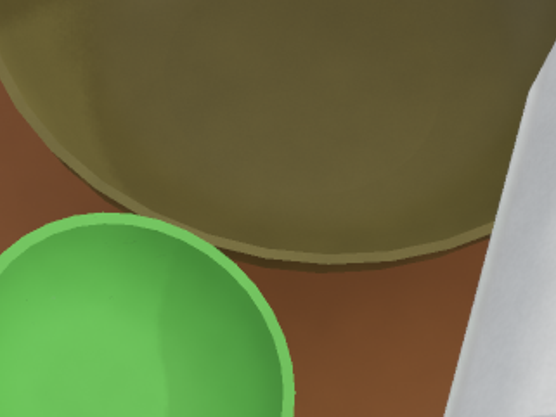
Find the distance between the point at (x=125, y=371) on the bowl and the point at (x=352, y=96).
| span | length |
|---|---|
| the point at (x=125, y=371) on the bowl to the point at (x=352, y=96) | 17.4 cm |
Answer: 17.4 cm
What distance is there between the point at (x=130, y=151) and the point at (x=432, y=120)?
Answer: 10.4 cm
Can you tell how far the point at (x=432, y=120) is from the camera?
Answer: 128.1 cm
